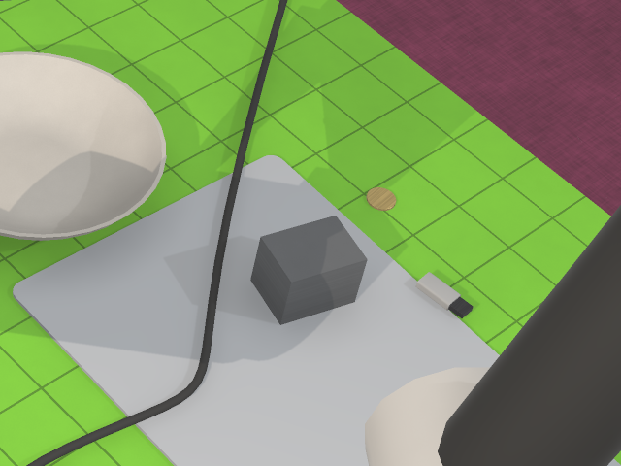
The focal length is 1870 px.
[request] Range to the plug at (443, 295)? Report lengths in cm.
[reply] 129
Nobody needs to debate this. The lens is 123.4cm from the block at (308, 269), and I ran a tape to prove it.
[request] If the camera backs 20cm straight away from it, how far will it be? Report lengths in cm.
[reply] 143.4
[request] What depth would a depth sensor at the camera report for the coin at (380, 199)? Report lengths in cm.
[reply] 135.5
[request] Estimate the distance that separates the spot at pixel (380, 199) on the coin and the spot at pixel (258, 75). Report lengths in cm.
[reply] 14.5
